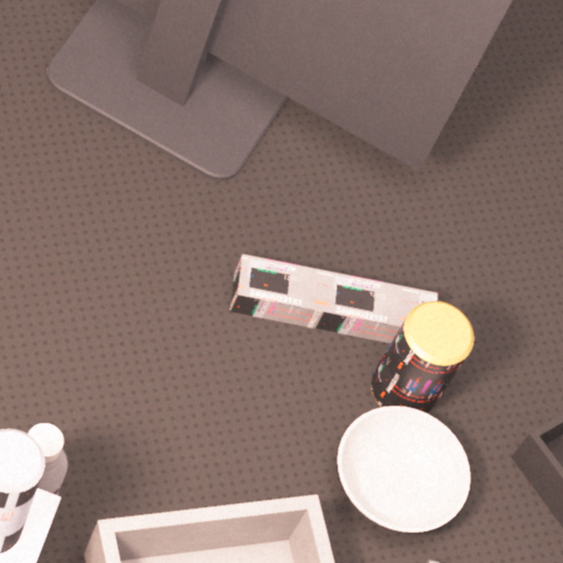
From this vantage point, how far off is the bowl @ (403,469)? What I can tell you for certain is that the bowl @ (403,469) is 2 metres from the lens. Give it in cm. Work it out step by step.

Depth = 200.0 cm (as stated)
There's nothing to calculate: the depth is 200.0 cm.
